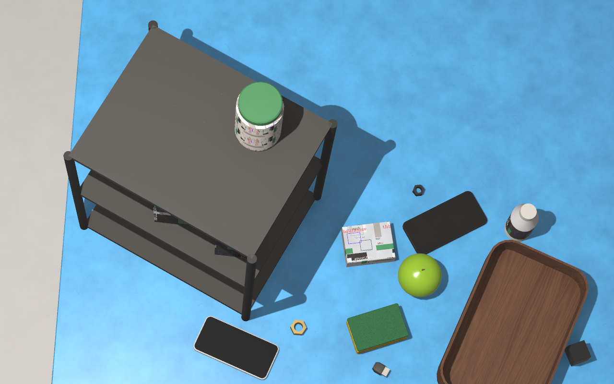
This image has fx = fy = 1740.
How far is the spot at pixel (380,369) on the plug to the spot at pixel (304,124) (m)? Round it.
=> 0.5 m
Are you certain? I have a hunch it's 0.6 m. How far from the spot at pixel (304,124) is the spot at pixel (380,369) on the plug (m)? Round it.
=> 0.5 m
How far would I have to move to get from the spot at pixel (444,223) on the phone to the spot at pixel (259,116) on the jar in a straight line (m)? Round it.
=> 0.6 m
